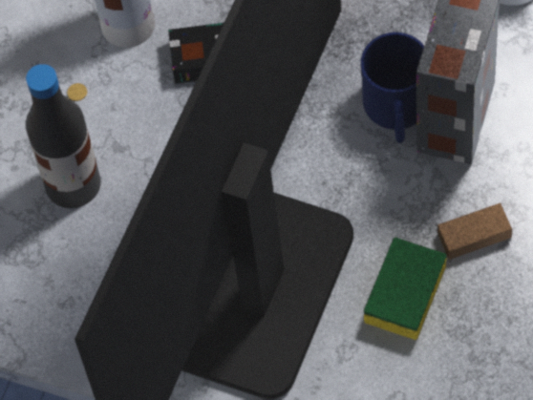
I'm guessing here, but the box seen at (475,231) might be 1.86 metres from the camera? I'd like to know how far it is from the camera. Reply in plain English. Roughly 2.4 metres from the viewpoint.
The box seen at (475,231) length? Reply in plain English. Looks like 0.07 metres.
